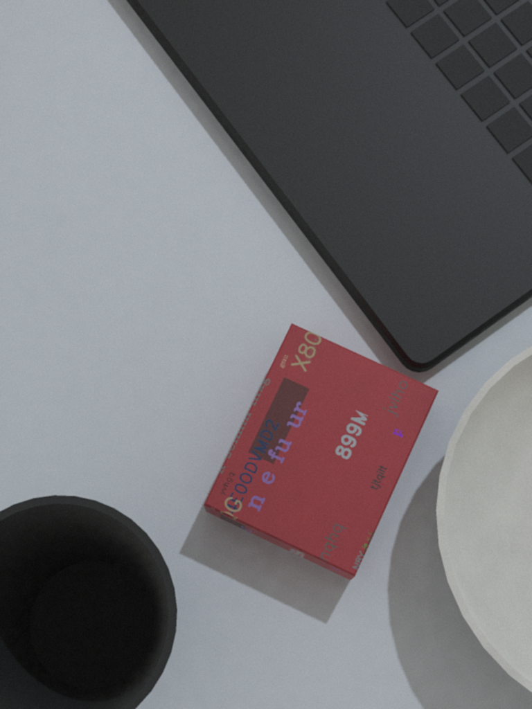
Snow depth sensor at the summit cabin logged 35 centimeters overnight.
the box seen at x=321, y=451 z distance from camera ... 54.4 centimeters
